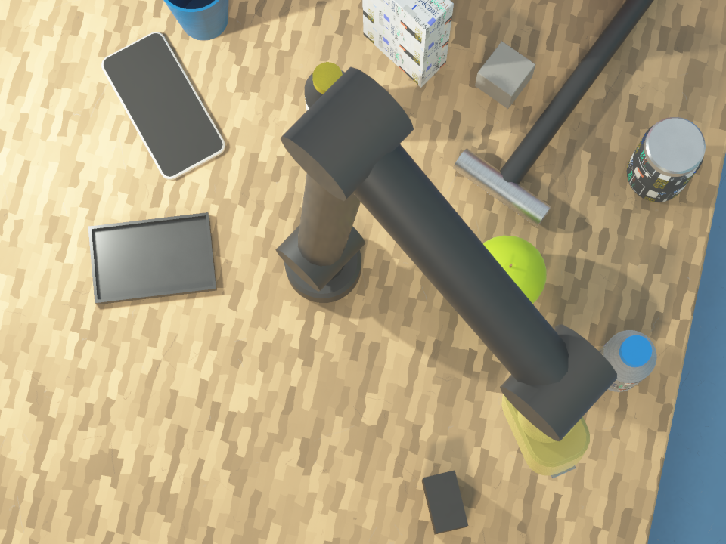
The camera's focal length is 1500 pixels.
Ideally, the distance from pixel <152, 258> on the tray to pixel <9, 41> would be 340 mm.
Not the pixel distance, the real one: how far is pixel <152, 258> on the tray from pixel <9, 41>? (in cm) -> 29.8cm
